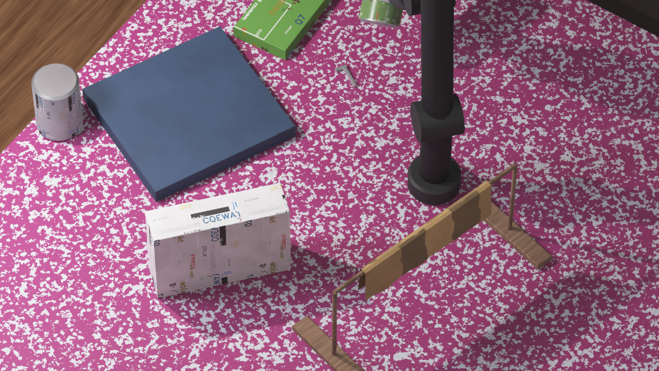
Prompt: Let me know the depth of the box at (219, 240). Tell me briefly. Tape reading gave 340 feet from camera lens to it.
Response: Roughly 15 feet. The 340 feet figure must have the wrong number or unit.

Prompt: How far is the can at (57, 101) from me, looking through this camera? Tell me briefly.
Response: It's roughly 15.6 feet from the lens.

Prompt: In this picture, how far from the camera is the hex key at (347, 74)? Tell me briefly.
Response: Looks like 16.1 feet.

